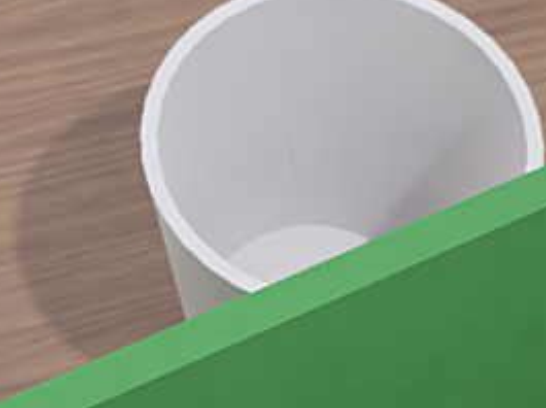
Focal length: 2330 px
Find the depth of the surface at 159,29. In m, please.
The depth at the surface at 159,29 is 0.553 meters.
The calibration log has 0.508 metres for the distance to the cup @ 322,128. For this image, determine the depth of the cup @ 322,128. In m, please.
The cup @ 322,128 is at a depth of 0.508 meters.
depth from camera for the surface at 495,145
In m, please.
The surface at 495,145 has a depth from the camera of 0.476 meters.
